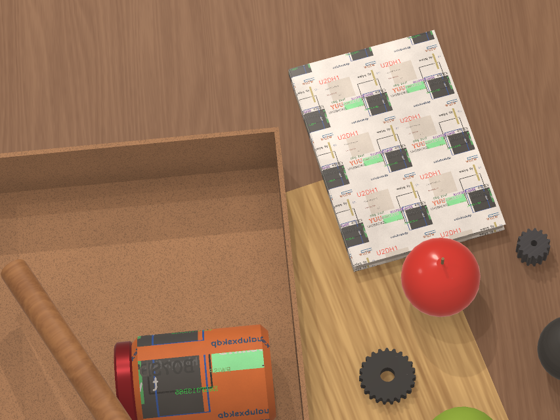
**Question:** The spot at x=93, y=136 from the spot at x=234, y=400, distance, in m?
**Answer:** I'd say 0.32m.

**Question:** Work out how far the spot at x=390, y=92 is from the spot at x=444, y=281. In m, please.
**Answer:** About 0.22m, straight-line.

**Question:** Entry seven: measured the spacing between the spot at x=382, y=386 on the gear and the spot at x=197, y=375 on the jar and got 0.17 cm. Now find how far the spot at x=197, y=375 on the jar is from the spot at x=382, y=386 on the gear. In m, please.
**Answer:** I think there's been a mix-up: it looks like 0.17m, not 0.17 cm.

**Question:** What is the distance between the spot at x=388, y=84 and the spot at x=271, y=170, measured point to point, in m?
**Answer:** Roughly 0.13m.

